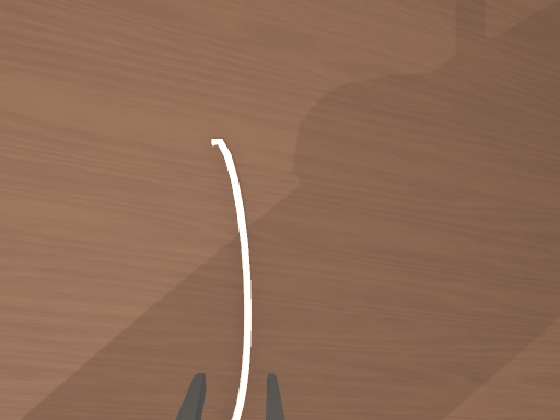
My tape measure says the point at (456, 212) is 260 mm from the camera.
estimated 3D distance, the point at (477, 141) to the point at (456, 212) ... 49 mm.
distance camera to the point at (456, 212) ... 260 mm.
